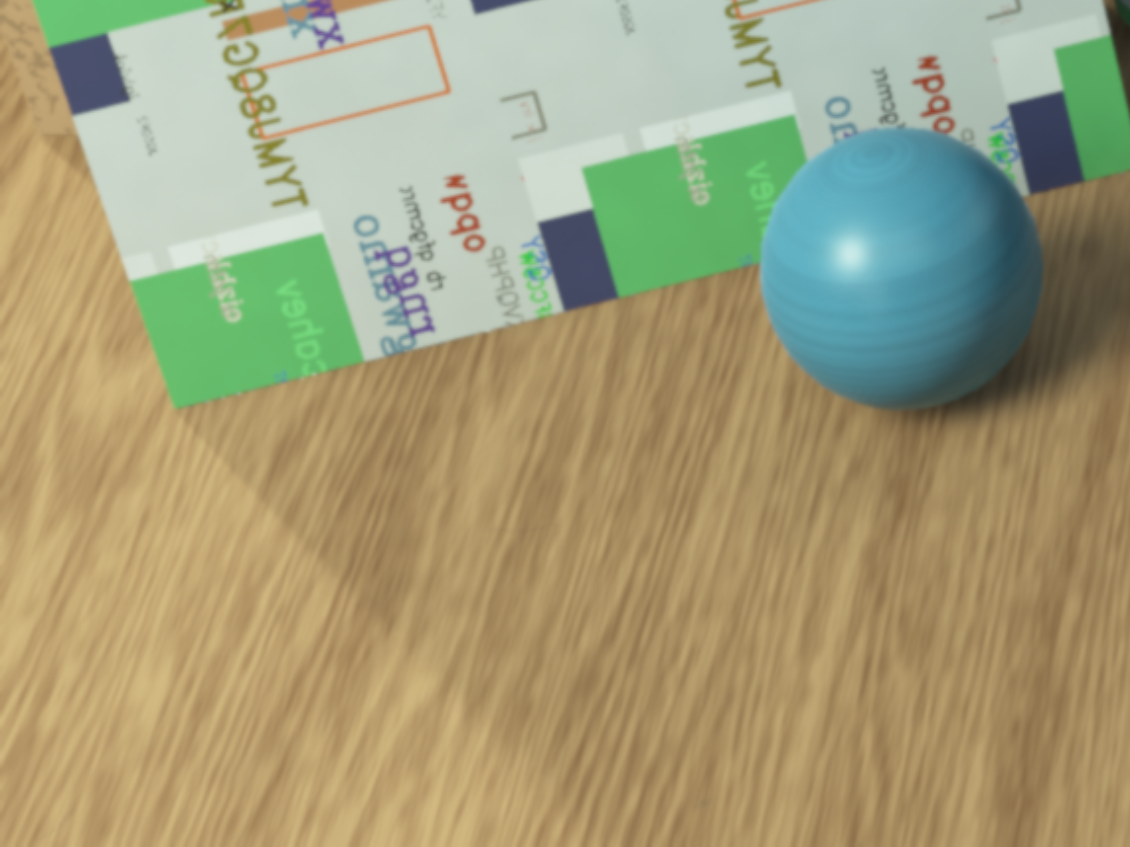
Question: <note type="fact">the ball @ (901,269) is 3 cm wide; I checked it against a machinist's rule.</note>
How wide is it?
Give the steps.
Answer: True size = 3.0 cm, as given
Answer: 3.0 cm
